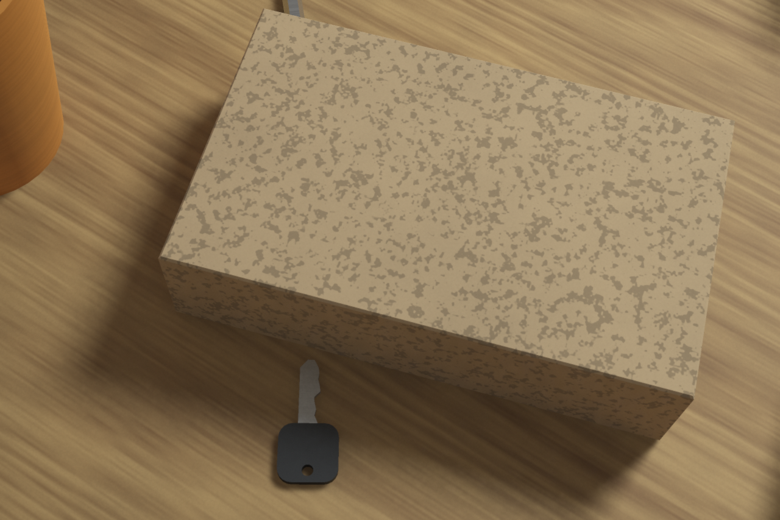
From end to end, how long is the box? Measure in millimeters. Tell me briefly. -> Estimated 179 millimetres.
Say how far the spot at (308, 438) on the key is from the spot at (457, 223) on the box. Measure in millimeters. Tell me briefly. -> Looks like 90 millimetres.
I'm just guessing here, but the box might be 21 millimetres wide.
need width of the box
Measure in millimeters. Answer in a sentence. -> I'd estimate 118 millimetres.
